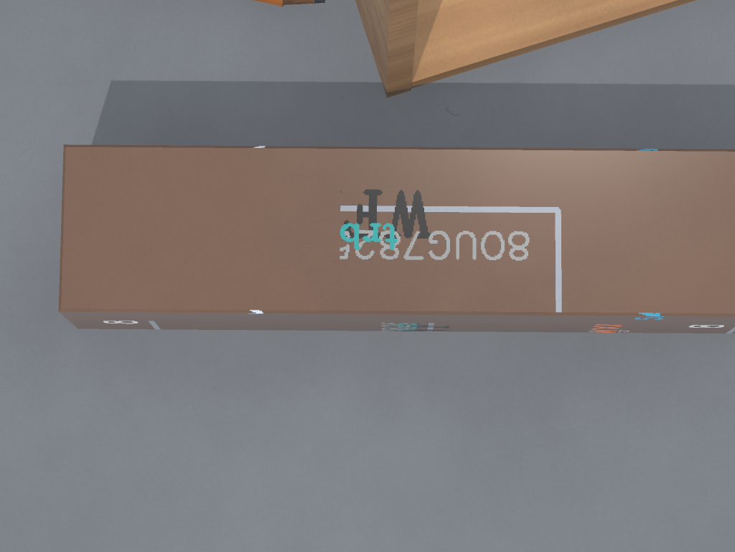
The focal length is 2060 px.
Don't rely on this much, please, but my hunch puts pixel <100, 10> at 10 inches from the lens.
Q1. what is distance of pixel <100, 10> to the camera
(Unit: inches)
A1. 24 inches

